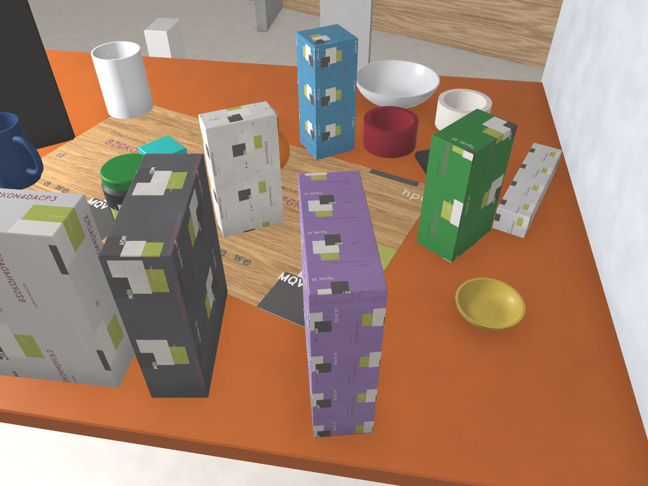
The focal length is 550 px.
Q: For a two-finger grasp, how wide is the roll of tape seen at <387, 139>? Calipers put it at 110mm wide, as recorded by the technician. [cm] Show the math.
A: Physical span ≈ 11.0 cm (as stated)
So the width is 11.0 cm.
